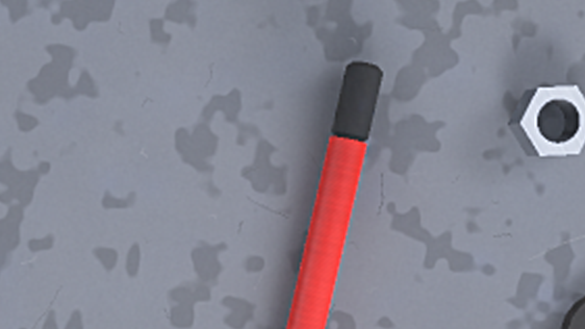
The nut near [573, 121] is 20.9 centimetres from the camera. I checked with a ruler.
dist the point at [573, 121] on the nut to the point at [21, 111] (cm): 10.9
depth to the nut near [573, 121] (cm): 20.9
